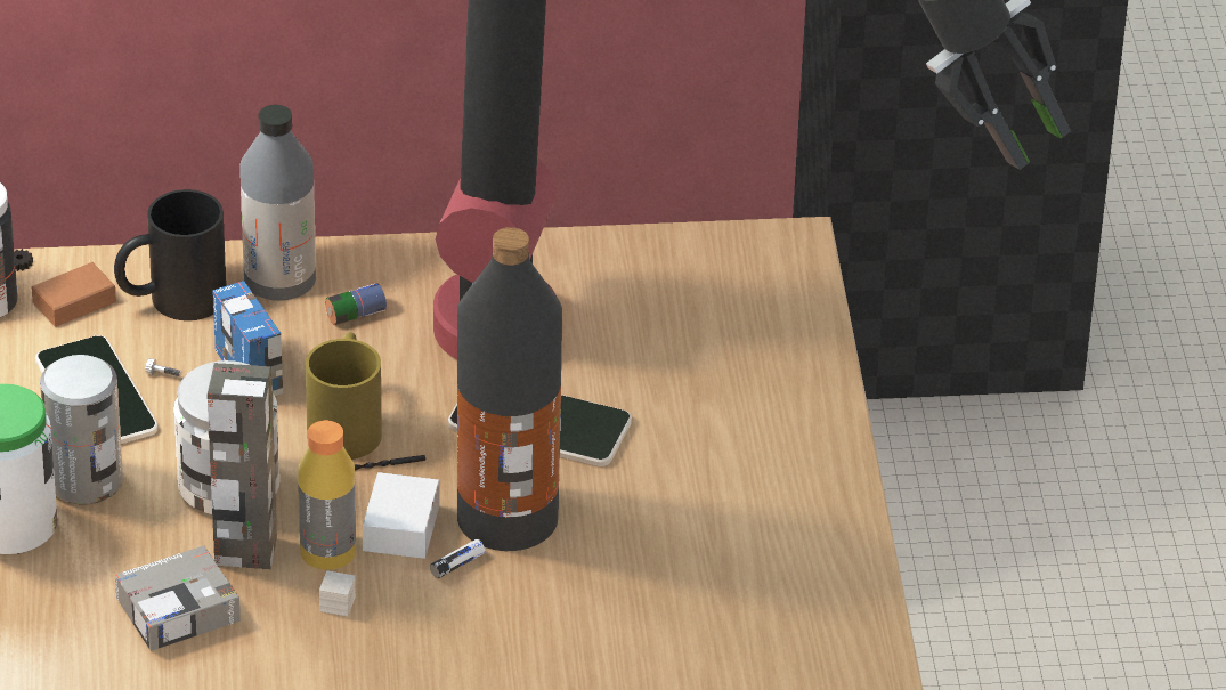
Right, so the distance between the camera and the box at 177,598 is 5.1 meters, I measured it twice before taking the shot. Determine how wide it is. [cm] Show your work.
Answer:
Distance from the camera = 510.0 cm (your figure)
Endpoints: (128, 614), (227, 580)
Span in the image = sqrt((227 - 128)**2 + (614 - 580)**2) = 105 px
Focal length ~ 4820 px
Physical span = distance from the camera * span in the image / focal length = 510.0 * 105 / 4820 = 11.1 cm
